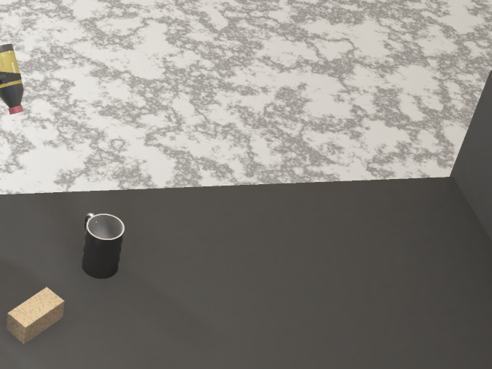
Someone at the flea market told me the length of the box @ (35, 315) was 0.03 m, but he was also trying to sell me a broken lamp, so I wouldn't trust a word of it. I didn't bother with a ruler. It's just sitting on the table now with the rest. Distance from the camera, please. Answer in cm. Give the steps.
Actual size ≈ 10.7 cm
Endpoints: (10, 332), (59, 297)
Apparent size = √((59 - 10)² + (332 - 297)²) = 60 px
Focal length ≈ 1150 px
Depth = focal length · actual size / apparent size = 1150 · 10.7 / 60 = 205.1 cm
